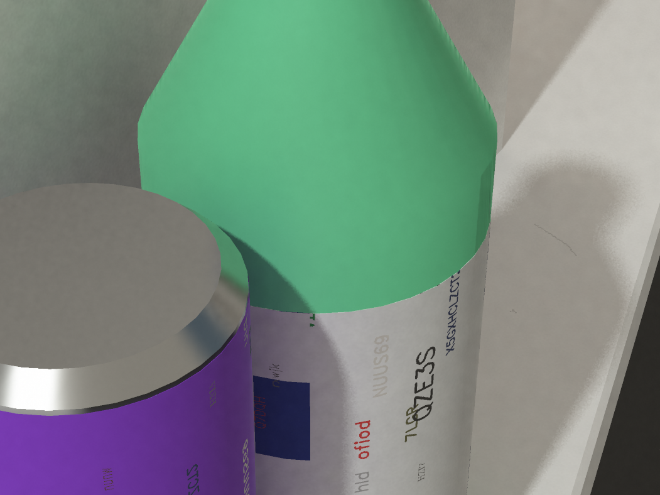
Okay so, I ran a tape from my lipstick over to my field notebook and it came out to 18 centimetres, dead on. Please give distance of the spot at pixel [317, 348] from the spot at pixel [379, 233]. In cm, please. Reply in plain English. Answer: Around 2.6 centimetres, point to point.
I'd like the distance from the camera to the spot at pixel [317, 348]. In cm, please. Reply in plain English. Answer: 26.9 centimetres, roughly.
